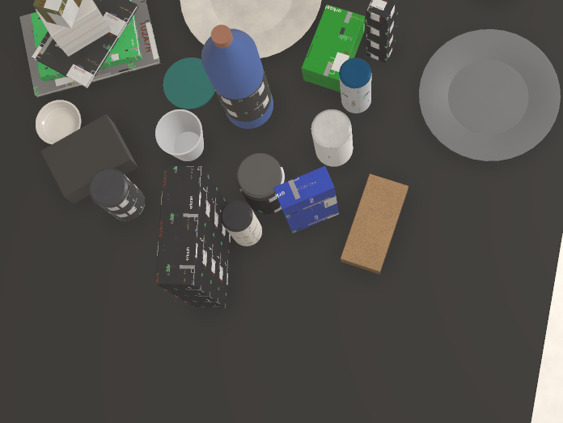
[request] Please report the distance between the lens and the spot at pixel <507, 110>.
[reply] 1.55 metres
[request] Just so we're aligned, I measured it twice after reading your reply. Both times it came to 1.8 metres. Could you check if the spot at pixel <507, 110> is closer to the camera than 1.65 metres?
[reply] no
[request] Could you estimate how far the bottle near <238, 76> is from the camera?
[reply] 1.58 metres
